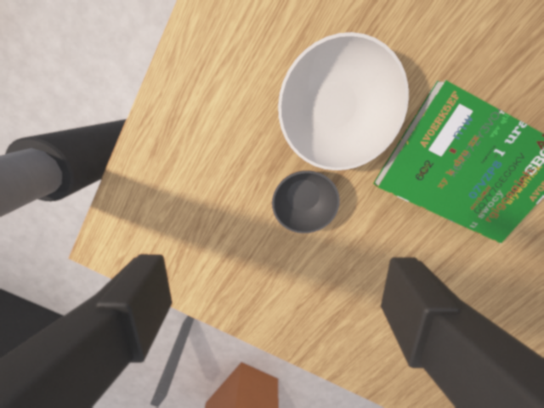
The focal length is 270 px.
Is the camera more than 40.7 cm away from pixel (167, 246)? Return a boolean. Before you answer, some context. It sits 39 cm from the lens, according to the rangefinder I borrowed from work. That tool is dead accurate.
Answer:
false
